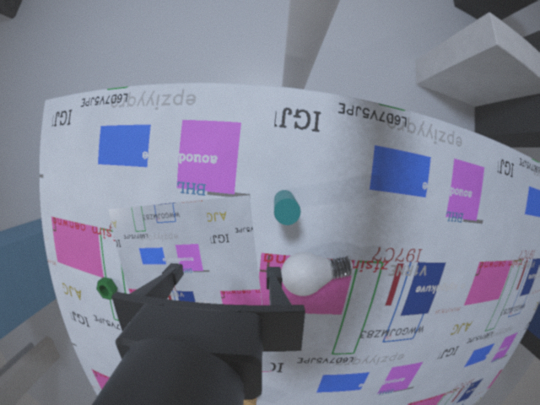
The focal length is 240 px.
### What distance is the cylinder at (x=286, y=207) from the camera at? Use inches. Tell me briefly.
8.6 inches.

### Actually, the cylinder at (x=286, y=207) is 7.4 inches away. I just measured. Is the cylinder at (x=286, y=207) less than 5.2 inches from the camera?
no

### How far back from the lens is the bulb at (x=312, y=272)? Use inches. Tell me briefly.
It's 8.5 inches away.

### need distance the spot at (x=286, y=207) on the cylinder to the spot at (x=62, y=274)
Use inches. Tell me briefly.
I get 14.8 inches.

